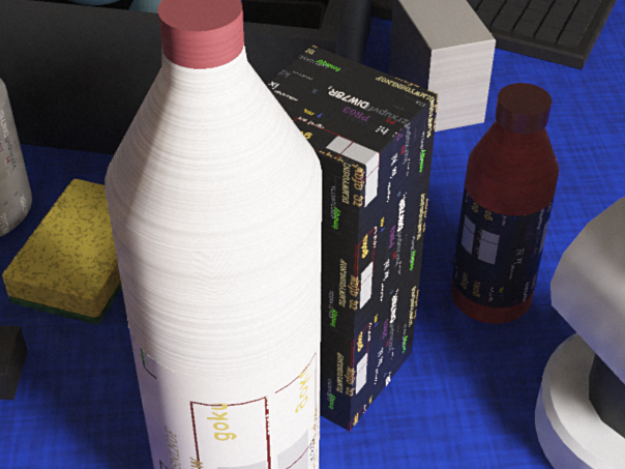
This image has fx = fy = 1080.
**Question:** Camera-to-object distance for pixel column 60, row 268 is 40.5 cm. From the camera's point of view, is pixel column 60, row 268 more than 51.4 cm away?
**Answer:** no

